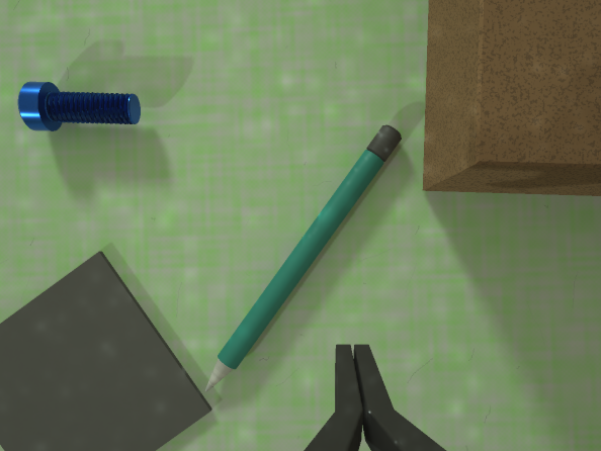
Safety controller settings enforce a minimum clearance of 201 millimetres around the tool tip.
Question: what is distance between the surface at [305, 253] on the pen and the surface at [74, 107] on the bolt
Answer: ~103 millimetres.

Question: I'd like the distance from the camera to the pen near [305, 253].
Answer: ~186 millimetres.

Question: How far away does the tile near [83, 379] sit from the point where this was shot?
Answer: ~195 millimetres.

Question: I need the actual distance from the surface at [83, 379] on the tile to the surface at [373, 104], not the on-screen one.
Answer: ~159 millimetres.

